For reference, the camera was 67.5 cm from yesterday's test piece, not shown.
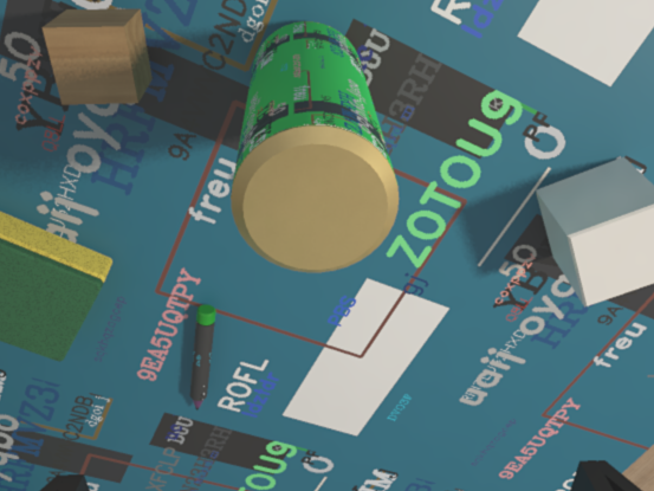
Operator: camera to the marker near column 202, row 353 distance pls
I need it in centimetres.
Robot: 38.5
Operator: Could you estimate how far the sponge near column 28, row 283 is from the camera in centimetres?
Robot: 33.1
